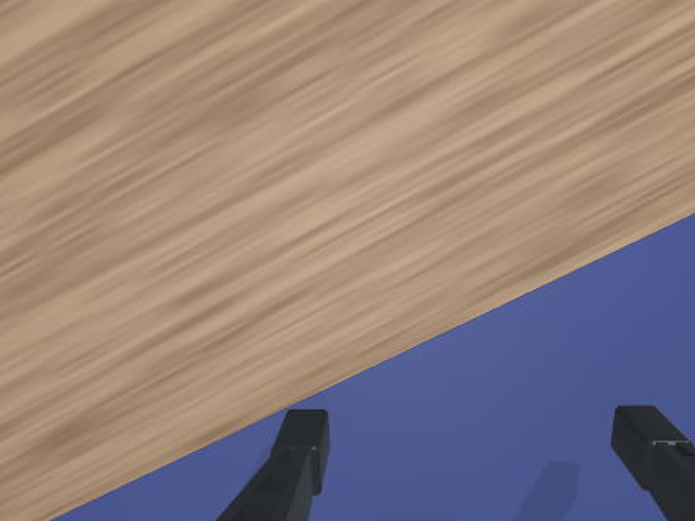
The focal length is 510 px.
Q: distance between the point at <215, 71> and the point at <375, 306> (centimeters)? 6.3
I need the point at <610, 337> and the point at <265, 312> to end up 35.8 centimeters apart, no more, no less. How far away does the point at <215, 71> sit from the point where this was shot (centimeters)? 11.5
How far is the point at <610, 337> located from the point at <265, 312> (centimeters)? 8.8
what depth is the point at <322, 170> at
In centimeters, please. 11.8
